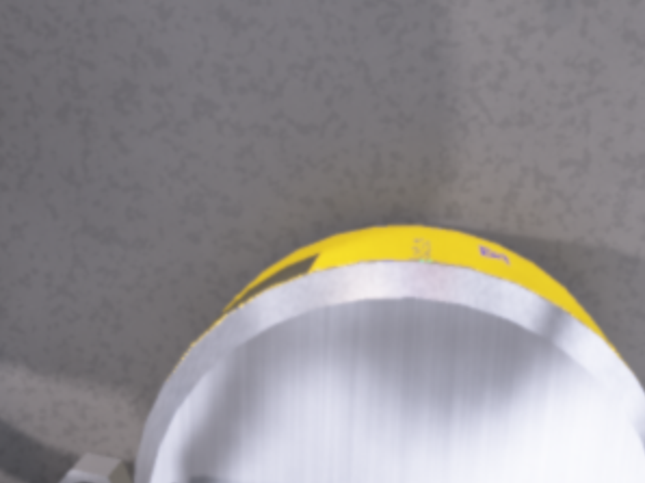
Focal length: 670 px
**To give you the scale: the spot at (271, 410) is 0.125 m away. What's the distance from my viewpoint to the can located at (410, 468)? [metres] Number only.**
0.124

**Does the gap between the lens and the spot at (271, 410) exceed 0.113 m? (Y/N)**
Y

